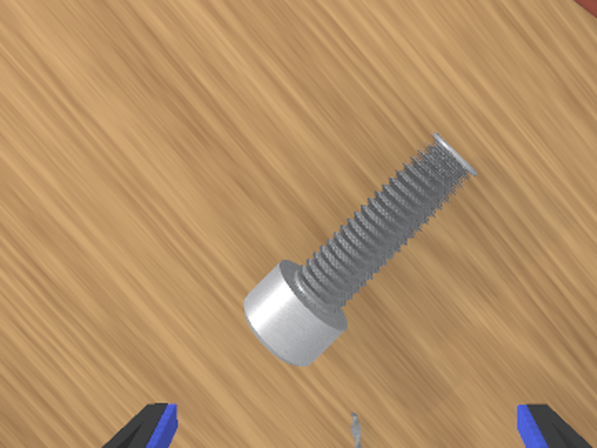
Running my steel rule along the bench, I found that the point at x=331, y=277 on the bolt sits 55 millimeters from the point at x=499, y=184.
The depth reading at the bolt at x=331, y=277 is 181 millimeters.
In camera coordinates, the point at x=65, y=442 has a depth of 223 millimeters.
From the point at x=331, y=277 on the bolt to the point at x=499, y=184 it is 55 millimeters.
